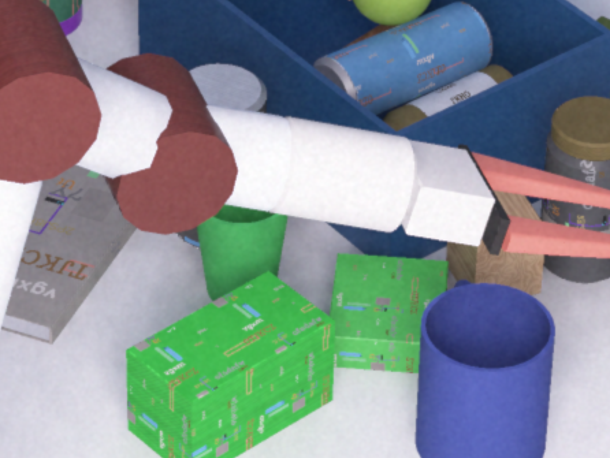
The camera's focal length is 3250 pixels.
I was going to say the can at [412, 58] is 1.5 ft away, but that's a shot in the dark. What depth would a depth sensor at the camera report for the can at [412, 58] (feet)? 7.6 ft.
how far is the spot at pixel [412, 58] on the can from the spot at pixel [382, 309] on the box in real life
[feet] 0.7 ft.
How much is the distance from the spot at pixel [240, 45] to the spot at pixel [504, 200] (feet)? 0.7 ft.
